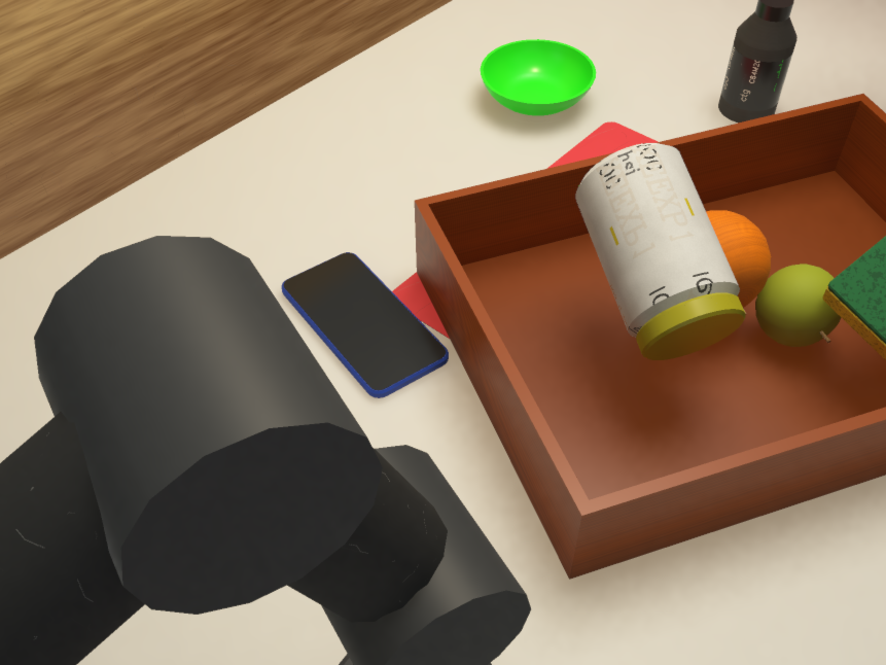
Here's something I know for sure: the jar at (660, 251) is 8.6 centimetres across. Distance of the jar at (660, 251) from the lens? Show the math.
Actual size ≈ 8.6 cm (as stated)
Edge pixels: (604, 272), (712, 229)
Size in the image = √((712 - 604)² + (272 - 229)²) = 116 px
Focal length ≈ 970 px
Depth = focal length · actual size / size in the image = 970 · 8.6 / 116 = 71.9 cm
